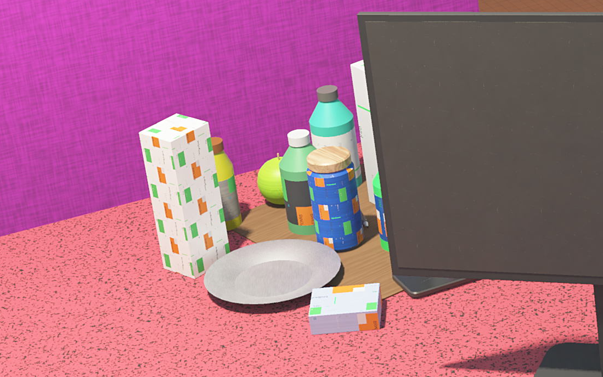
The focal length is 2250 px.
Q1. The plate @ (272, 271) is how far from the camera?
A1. It's roughly 3.04 m from the lens.

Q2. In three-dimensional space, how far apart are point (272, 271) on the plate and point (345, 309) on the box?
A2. 0.2 m or so.

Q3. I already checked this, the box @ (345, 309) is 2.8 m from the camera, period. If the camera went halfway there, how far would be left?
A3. That would be 1.4 m.

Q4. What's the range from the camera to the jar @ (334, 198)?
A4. 2.97 m.

